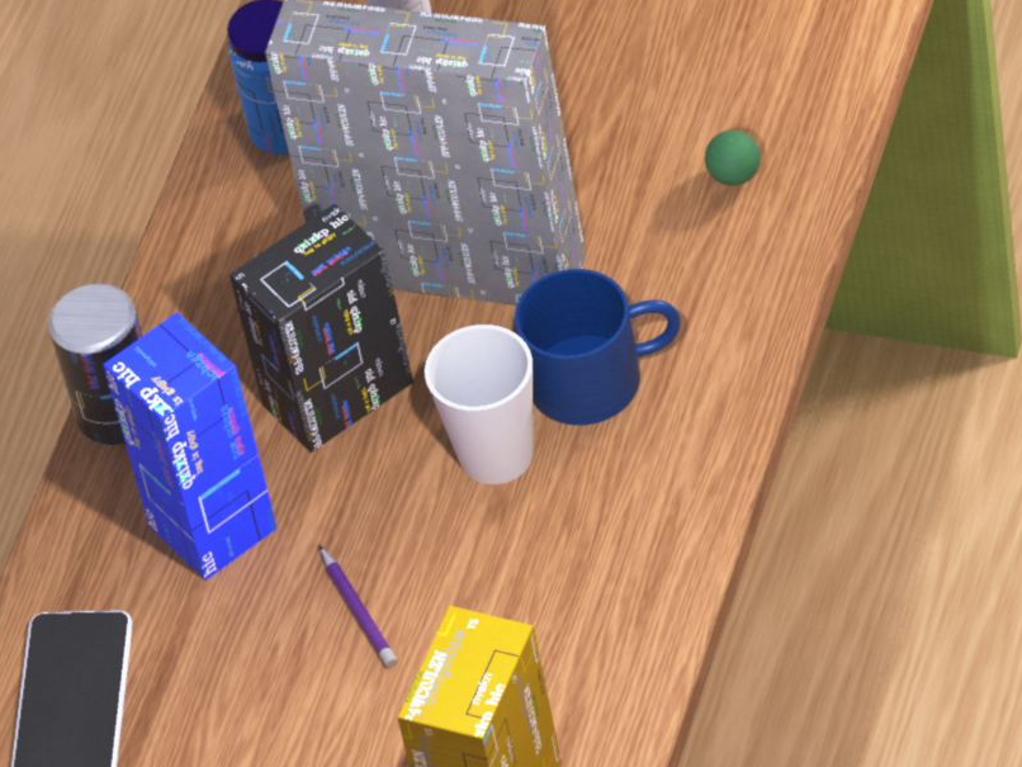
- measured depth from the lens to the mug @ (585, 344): 4.63 m
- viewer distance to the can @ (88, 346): 4.54 m
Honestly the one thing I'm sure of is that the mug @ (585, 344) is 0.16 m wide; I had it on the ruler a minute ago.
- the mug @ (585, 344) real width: 0.16 m
